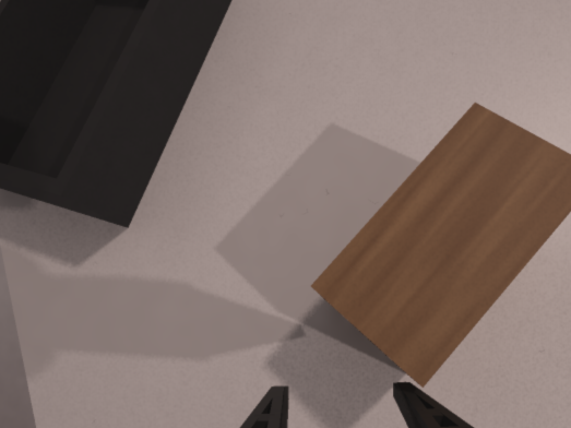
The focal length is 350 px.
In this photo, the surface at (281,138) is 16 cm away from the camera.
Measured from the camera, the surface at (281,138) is 16 cm away.
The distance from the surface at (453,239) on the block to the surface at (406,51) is 10.9 cm.
